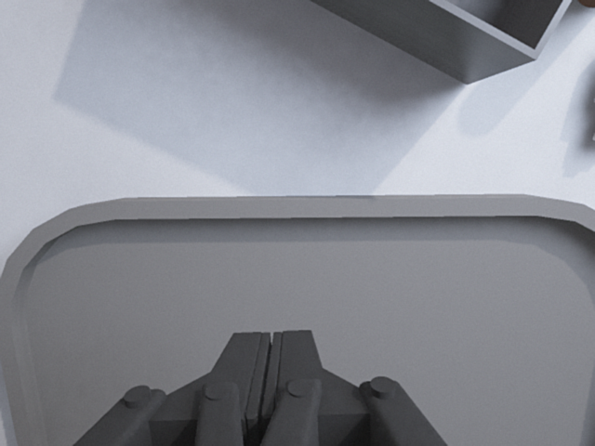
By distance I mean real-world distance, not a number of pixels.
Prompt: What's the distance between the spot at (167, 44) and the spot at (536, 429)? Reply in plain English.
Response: Somewhere around 0.254 metres.

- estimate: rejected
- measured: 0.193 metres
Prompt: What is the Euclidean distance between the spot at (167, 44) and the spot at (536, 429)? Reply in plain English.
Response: 0.193 metres

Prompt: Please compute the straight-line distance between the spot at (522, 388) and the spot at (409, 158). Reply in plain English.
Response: Straight line: 0.098 metres.

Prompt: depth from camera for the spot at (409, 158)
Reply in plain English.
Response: The depth is 0.122 metres.

